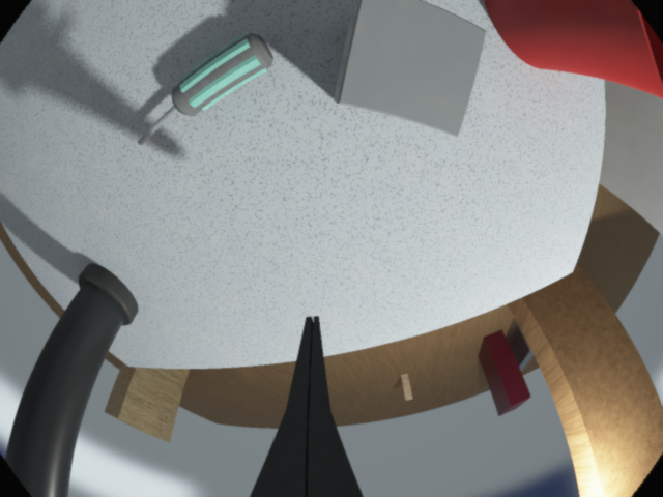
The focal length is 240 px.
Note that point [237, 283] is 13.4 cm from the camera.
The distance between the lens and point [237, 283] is 13.4 cm.
